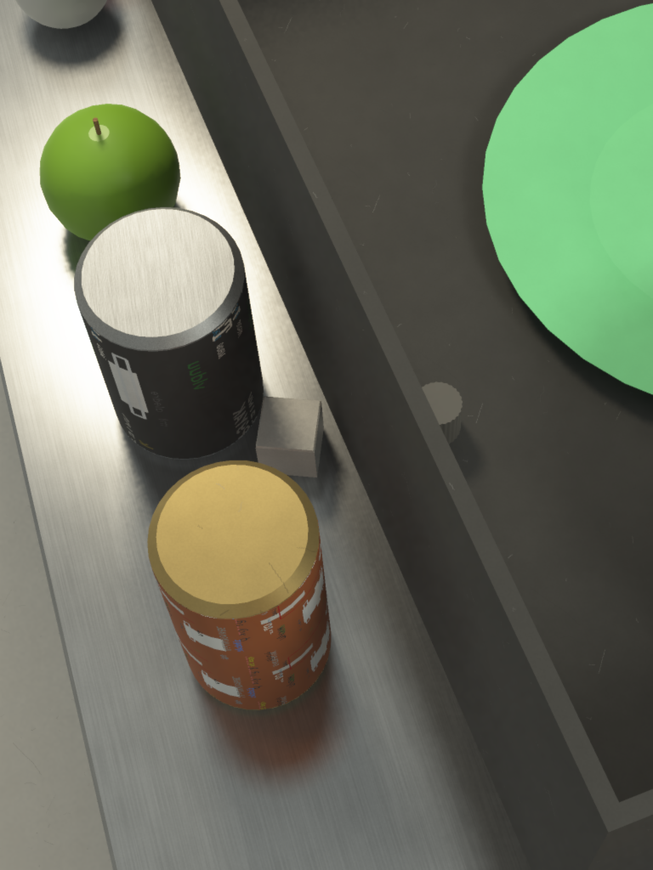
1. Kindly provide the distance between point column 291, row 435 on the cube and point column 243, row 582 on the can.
14.7 centimetres
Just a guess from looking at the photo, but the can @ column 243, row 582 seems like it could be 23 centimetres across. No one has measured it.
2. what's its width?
6.3 centimetres
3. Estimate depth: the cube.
68.4 centimetres
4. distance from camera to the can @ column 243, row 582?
54.9 centimetres
